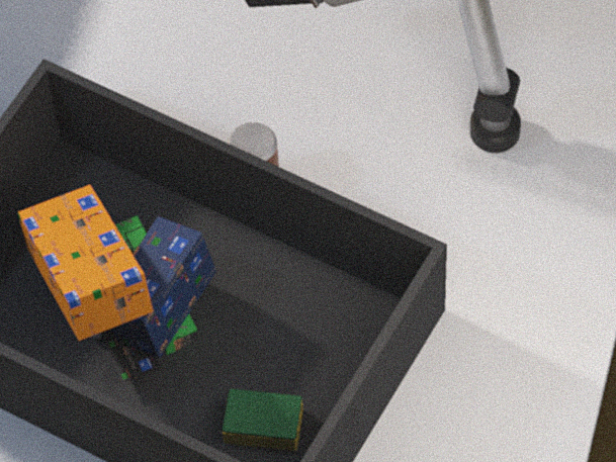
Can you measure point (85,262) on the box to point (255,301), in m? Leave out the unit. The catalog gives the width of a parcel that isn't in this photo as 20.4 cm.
0.27

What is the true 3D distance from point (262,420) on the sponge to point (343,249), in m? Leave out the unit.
0.26

